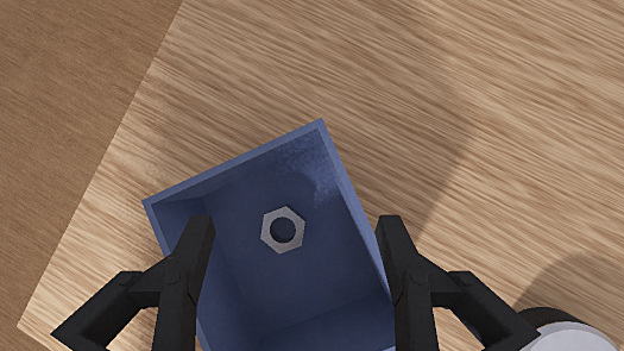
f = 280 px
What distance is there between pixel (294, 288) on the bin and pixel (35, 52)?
156.9 cm
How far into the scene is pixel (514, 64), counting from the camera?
27 cm
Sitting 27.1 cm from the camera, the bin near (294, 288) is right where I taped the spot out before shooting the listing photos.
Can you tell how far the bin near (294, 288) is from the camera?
27.1 cm
